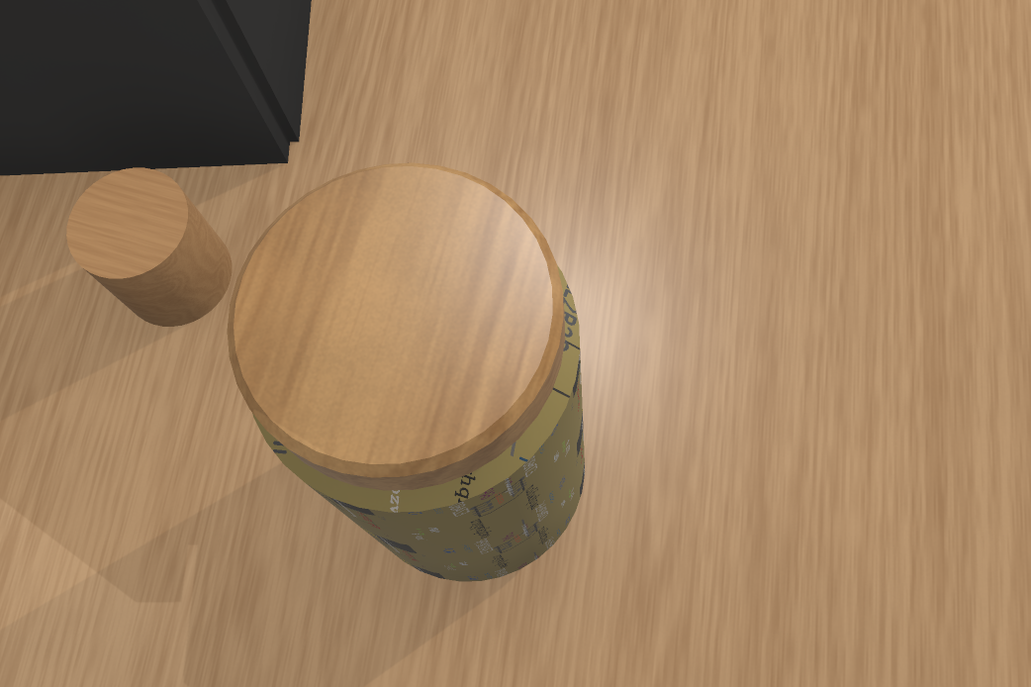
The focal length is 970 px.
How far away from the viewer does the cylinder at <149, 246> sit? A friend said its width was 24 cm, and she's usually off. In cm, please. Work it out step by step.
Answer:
Actual span ≈ 3.8 cm
Edges: (108, 289), (193, 205)
Apparent span = √((193 − 108)² + (289 − 205)²) = 120 px
Depth = focal length × actual span ÷ apparent span = 970 × 3.8 ÷ 120 = 30.7 cm
